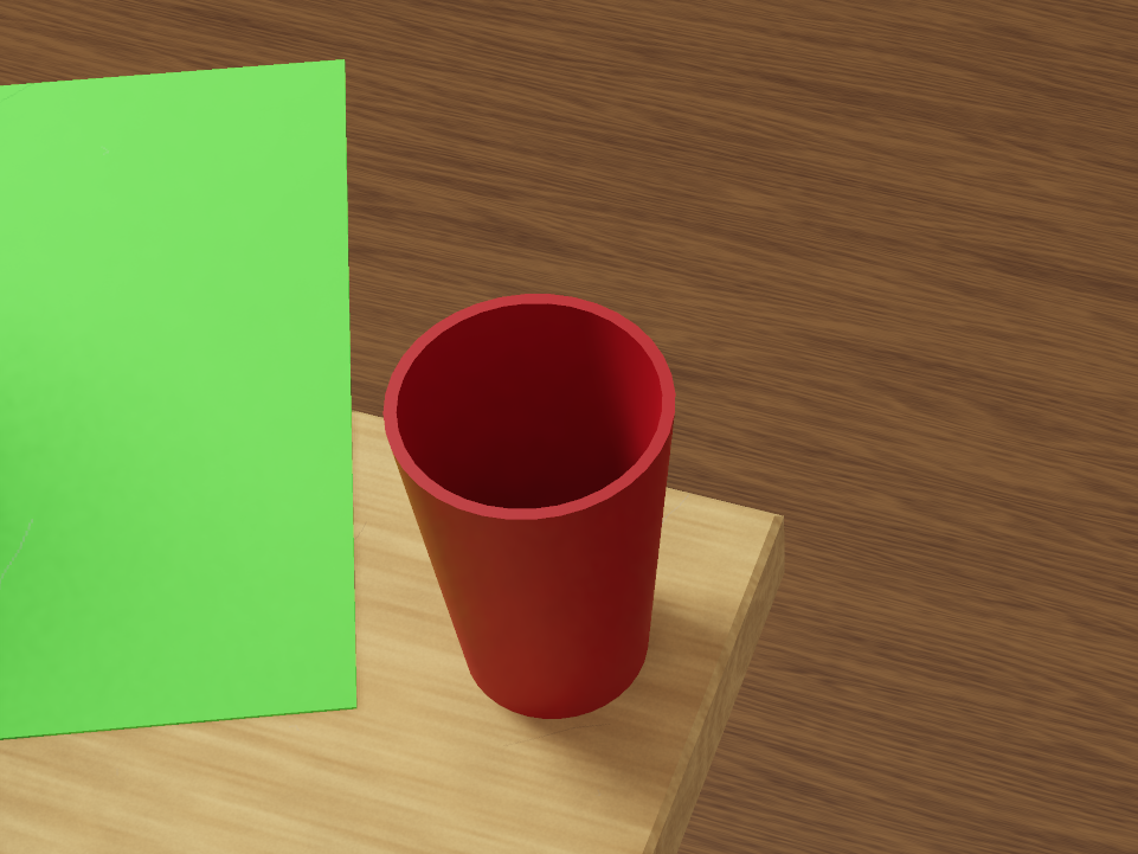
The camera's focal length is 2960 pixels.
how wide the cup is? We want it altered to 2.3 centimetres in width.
6.1 centimetres
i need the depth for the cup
73 centimetres
